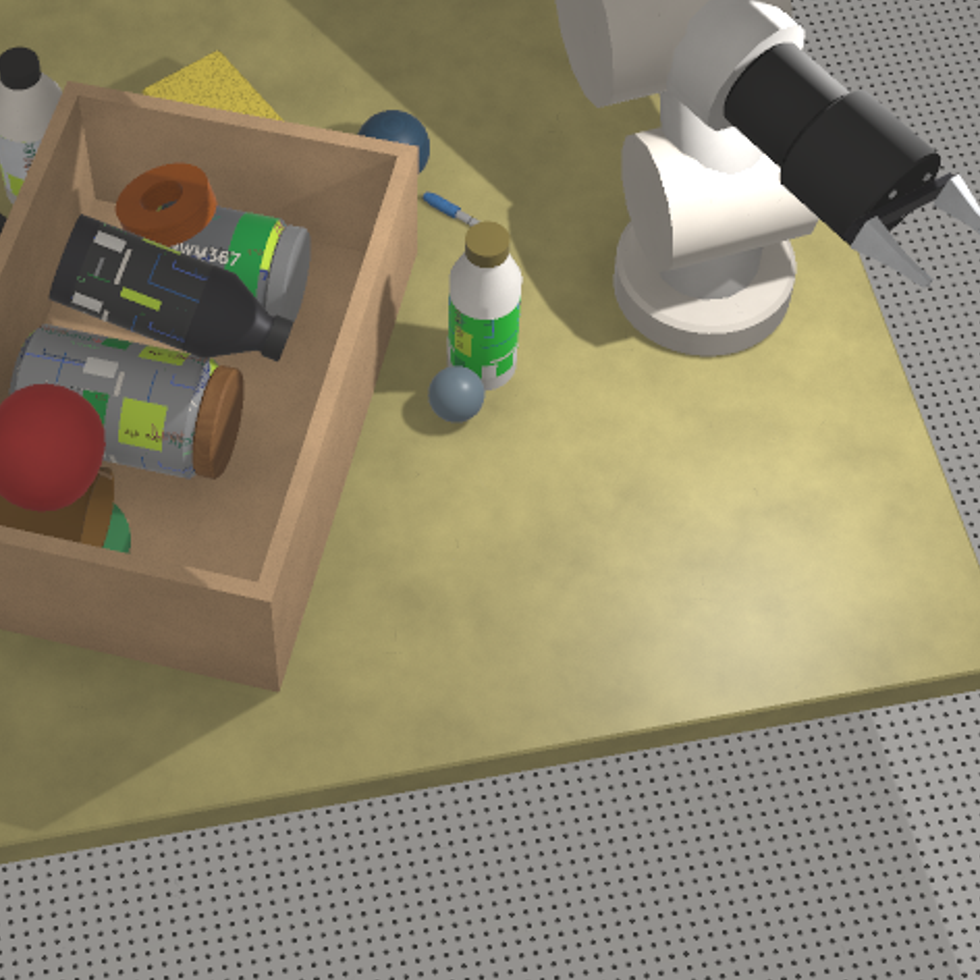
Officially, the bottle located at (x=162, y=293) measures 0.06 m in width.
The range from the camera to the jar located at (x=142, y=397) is 1.58 m.
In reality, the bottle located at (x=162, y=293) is 0.06 m wide.
